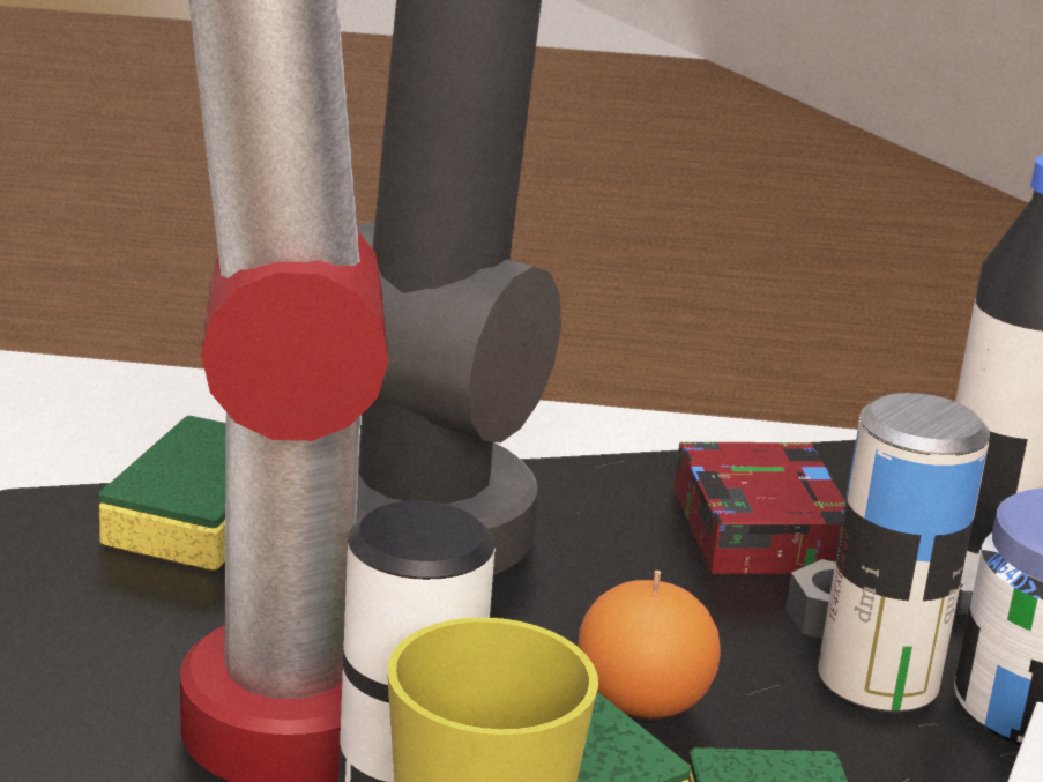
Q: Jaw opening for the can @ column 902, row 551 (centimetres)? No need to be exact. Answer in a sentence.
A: I'd estimate 5 centimetres.
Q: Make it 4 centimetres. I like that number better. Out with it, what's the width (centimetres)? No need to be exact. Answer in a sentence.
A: It measures about 5 centimetres.
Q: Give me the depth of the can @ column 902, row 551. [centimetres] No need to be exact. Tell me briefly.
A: Roughly 79 centimetres from the viewpoint.
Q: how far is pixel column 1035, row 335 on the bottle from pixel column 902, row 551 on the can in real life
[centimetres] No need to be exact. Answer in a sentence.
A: I'd say 21 centimetres.
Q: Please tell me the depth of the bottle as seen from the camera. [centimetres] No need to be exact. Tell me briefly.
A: 94 centimetres, roughly.
